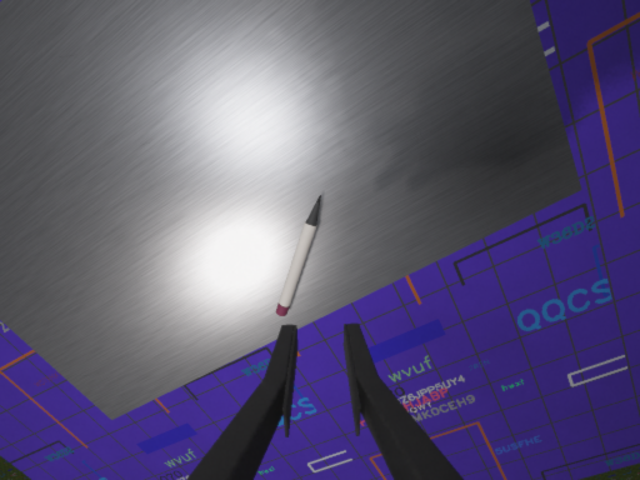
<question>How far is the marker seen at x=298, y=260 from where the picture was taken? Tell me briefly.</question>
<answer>Looks like 208 millimeters.</answer>
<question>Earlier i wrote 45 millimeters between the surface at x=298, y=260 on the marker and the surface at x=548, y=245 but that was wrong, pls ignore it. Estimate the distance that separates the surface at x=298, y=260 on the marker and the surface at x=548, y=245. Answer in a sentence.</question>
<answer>My estimate is 226 millimeters.</answer>
